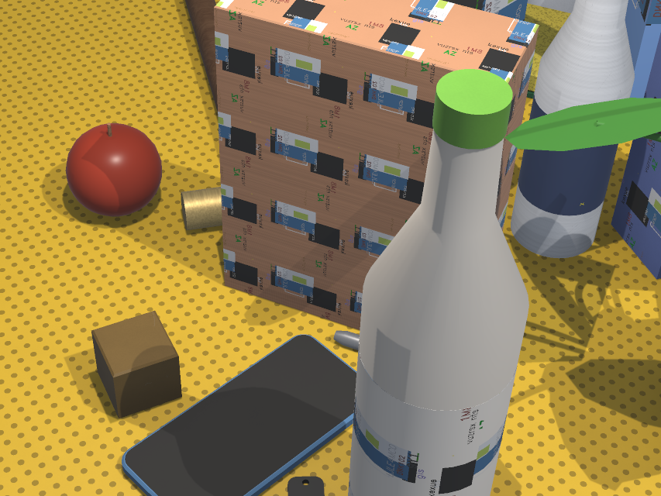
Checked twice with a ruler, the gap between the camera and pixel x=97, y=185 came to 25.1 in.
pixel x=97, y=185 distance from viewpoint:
25.1 in
